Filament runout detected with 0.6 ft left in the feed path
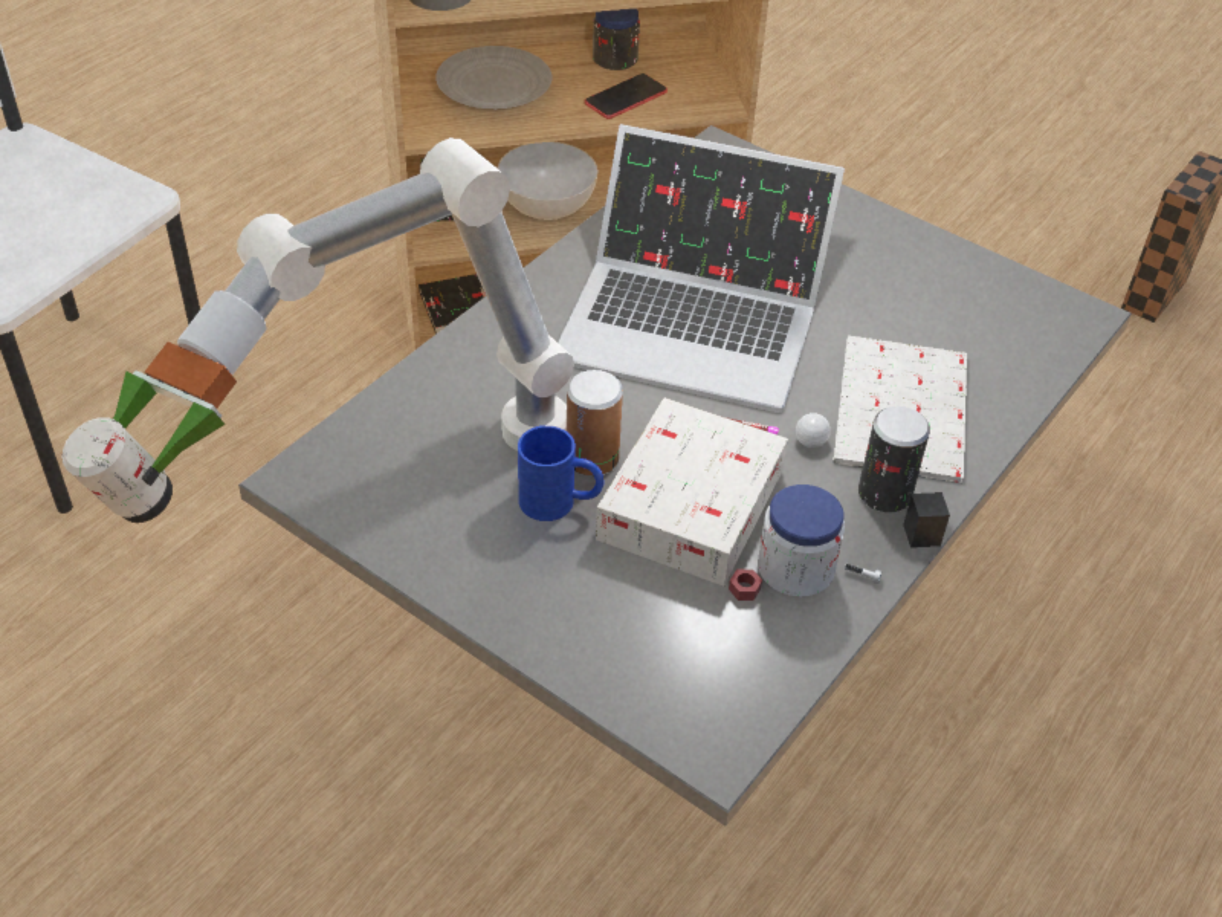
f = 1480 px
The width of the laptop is 1 ft.
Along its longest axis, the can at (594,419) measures 0.4 ft.
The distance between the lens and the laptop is 6.7 ft.
